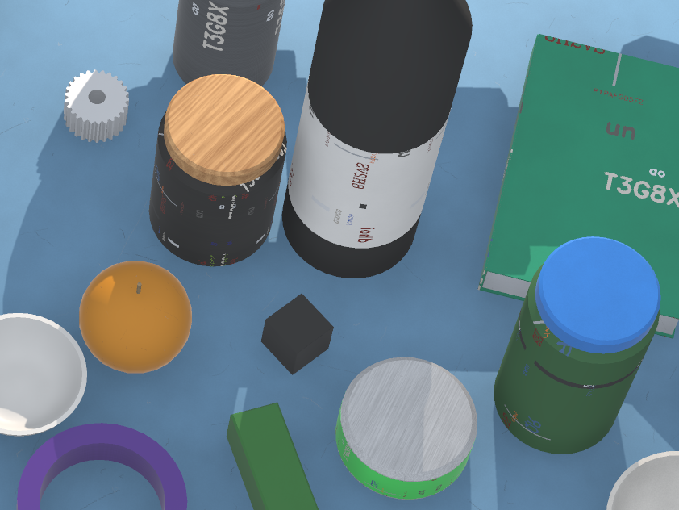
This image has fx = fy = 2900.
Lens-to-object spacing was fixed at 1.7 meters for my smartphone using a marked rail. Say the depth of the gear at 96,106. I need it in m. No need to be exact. about 1.9 meters
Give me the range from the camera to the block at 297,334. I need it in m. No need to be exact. about 1.8 meters
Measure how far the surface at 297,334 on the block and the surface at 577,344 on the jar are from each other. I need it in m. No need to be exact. about 0.2 meters
